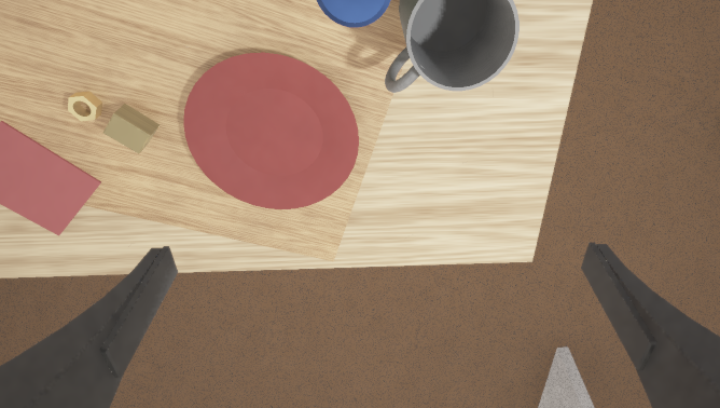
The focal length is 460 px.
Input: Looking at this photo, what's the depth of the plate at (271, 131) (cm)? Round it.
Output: 50
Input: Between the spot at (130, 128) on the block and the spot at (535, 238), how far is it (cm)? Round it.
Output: 49
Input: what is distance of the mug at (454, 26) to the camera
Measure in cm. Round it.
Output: 44
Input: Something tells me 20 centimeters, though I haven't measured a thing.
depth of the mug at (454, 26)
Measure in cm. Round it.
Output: 44
